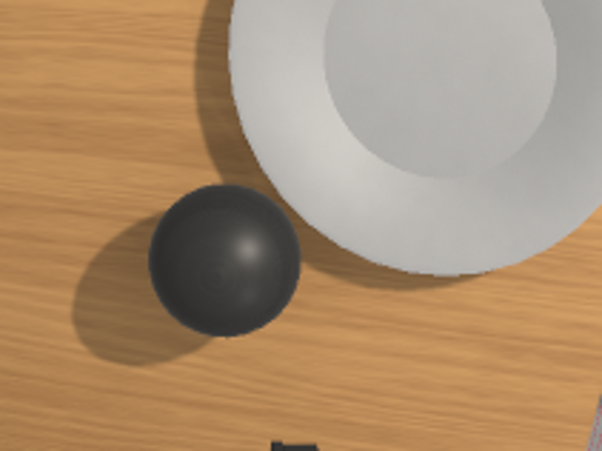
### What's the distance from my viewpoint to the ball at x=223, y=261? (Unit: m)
0.326

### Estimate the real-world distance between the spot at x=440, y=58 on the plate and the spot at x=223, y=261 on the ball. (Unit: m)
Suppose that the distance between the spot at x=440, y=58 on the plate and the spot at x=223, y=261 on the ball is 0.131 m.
0.131

